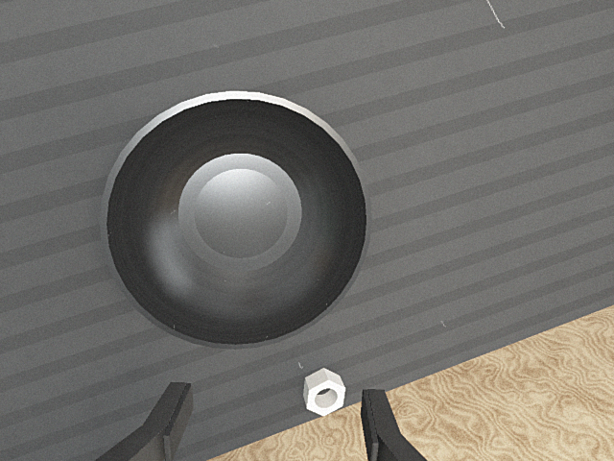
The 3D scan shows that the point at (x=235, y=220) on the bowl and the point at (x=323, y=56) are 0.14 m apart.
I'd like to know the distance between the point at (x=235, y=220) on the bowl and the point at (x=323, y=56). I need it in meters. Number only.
0.14
